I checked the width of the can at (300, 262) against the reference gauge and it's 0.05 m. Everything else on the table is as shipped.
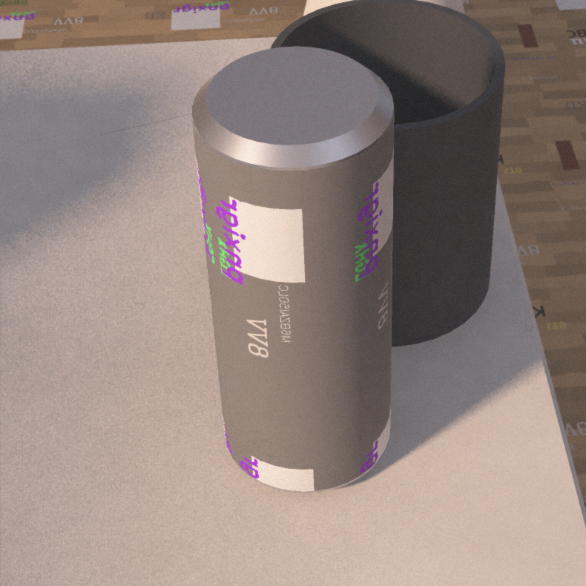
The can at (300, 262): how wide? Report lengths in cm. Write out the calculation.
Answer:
True size: about 5.0 cm (as stated)
There's nothing to calculate: the width is 5.0 cm.
